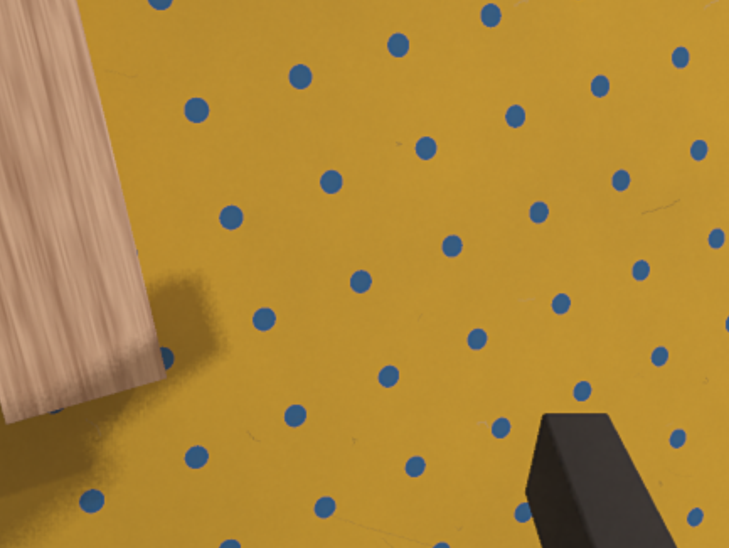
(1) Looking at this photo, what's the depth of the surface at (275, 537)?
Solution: roughly 202 mm
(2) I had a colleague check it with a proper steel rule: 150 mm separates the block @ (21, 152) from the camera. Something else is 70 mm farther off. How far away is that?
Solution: 220 mm
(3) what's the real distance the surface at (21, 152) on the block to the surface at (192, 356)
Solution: roughly 61 mm
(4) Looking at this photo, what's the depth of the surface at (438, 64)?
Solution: roughly 198 mm
